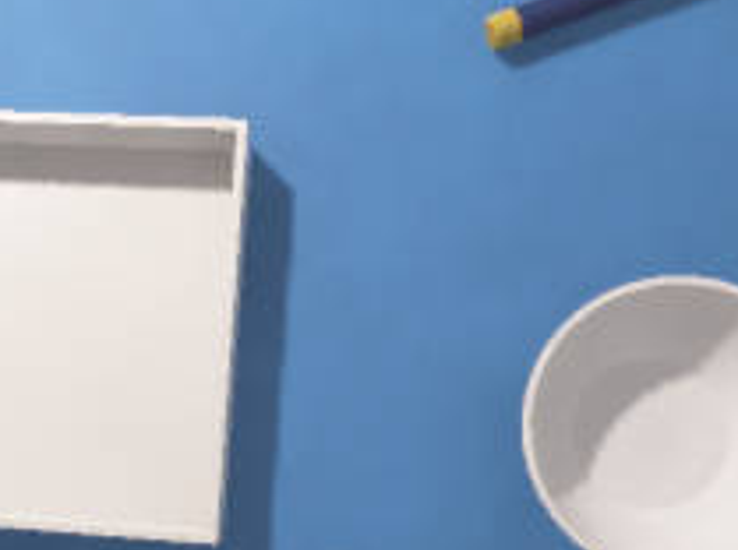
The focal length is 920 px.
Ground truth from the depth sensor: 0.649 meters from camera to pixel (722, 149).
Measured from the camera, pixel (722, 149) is 0.649 meters away.
